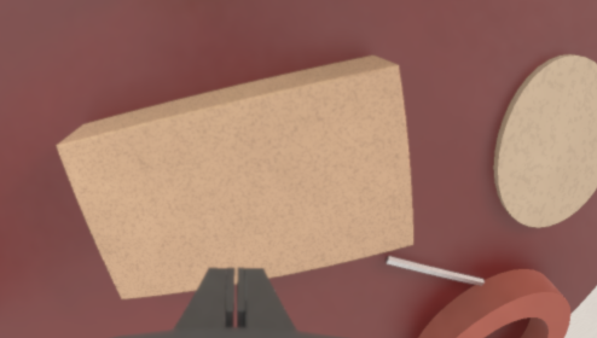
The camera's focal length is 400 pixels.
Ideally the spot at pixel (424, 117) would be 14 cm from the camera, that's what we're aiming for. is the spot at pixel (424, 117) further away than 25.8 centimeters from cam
nope
